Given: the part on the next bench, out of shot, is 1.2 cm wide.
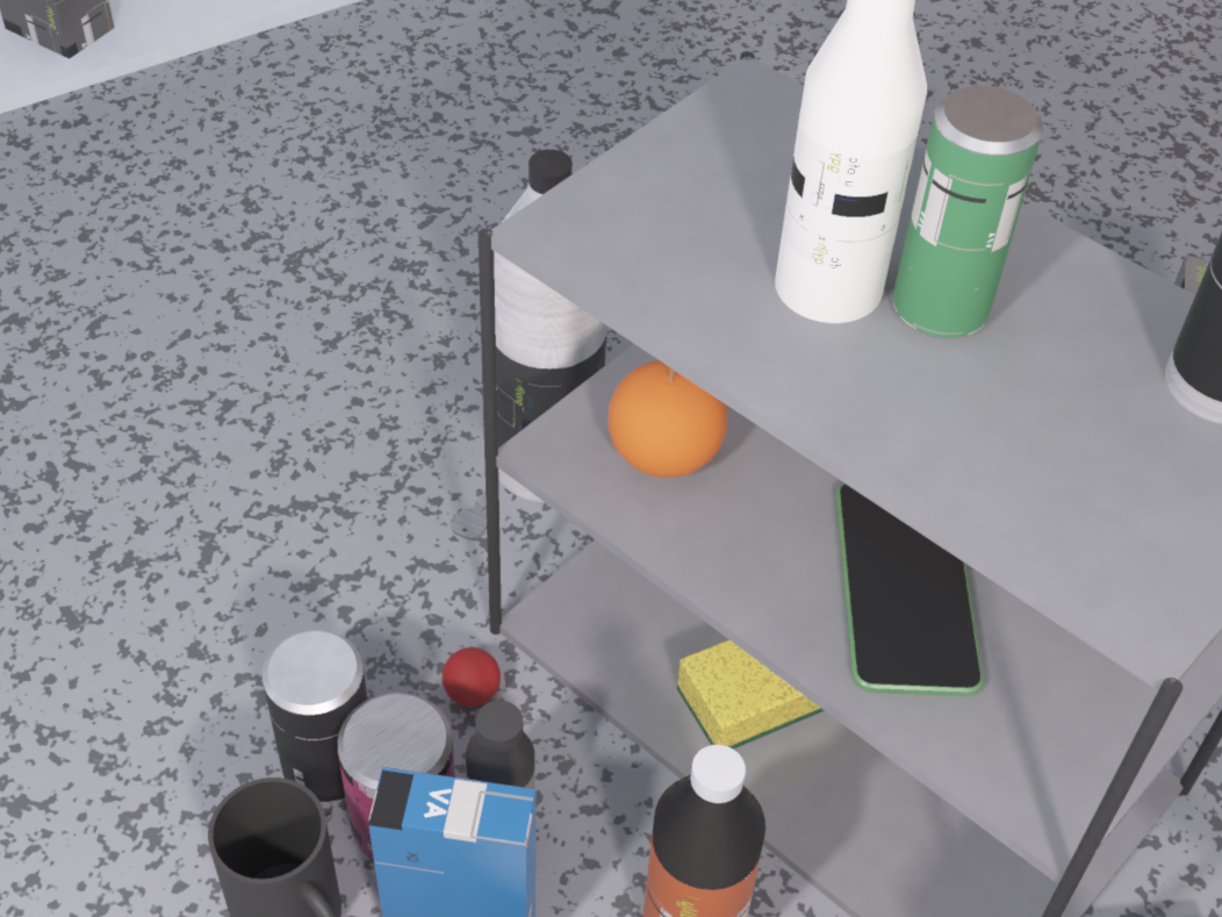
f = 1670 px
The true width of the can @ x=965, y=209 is 5.1 cm.
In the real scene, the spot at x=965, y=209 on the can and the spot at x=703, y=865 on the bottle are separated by 40.4 cm, point to point.
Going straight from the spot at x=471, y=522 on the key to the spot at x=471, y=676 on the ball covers 17.3 cm.
